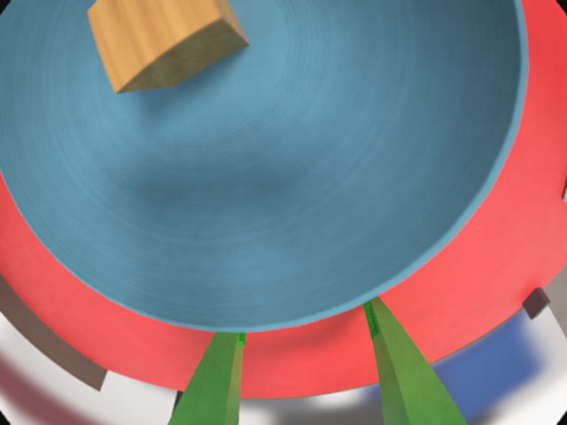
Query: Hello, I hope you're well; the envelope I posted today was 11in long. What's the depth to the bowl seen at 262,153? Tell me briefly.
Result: Roughly 2.7in.
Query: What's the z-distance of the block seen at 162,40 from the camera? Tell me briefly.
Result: Roughly 1.1in from the viewpoint.
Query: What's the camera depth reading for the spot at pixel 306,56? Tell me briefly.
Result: About 2.1in.
